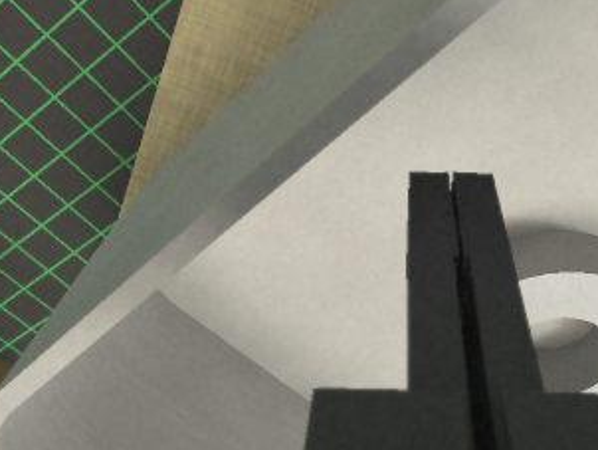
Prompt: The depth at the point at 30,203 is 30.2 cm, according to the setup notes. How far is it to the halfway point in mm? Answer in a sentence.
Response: That would be 151 mm.

